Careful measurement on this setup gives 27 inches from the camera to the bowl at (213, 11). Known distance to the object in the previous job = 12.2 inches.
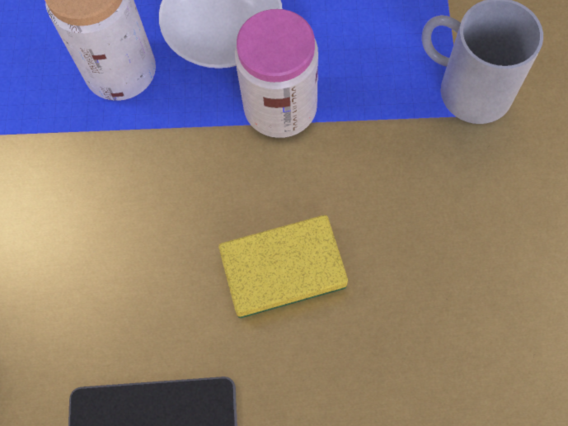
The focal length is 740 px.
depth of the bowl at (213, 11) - 27 inches
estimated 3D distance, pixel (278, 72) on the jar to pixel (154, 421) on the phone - 10.9 inches
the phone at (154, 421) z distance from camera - 21.9 inches
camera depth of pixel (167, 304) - 23.4 inches
